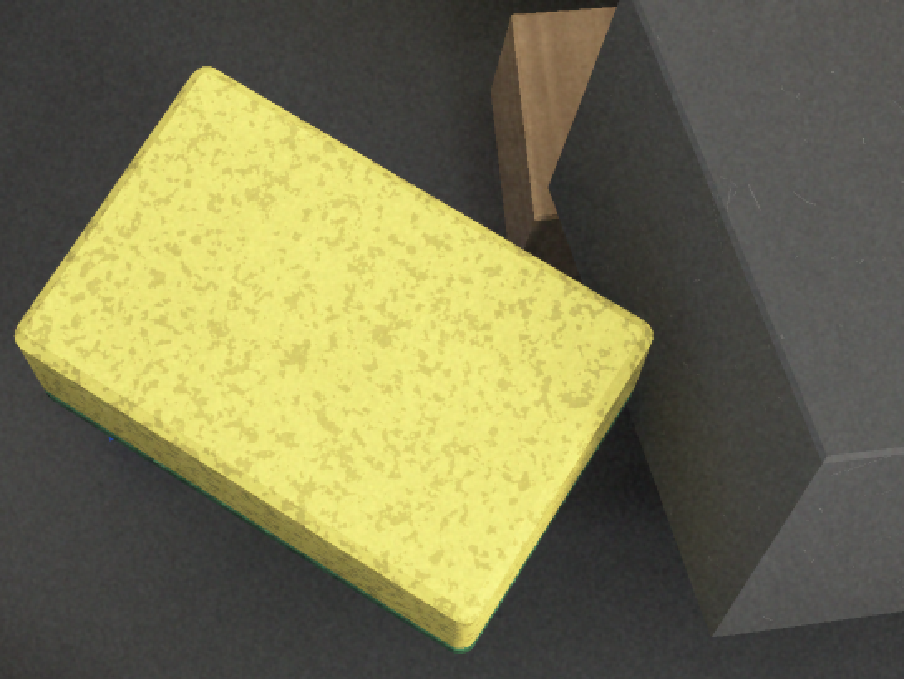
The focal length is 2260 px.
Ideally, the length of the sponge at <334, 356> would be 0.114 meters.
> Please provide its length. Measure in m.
0.094 meters
